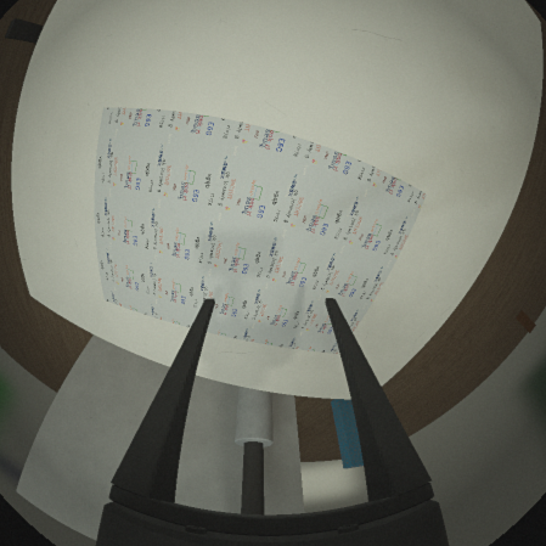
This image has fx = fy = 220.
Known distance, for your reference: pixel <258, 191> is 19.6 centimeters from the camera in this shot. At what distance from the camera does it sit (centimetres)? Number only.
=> 19.6
